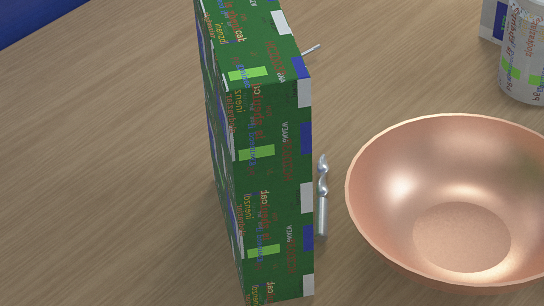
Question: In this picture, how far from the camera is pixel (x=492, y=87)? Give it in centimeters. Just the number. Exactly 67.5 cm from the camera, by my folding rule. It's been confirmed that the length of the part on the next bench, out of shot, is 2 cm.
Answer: 67.5

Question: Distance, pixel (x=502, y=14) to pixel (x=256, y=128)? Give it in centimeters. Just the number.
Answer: 32.8

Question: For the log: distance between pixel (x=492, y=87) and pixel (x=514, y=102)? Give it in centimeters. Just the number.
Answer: 2.3

